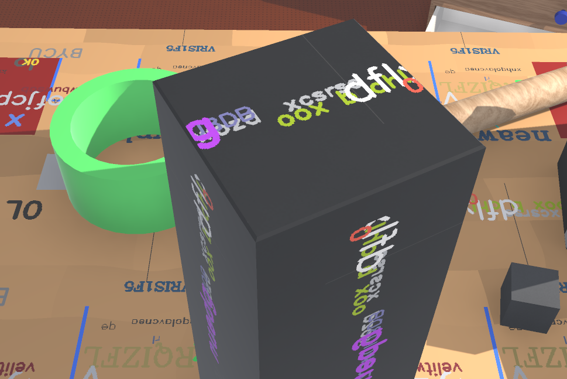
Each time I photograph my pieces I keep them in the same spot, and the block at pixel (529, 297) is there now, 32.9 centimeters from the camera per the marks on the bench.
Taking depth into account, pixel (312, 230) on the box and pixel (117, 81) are 27.2 centimeters apart.
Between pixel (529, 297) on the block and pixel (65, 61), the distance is 33 centimeters.
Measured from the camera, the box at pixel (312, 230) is 15.6 centimeters away.
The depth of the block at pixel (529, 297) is 32.9 centimeters.
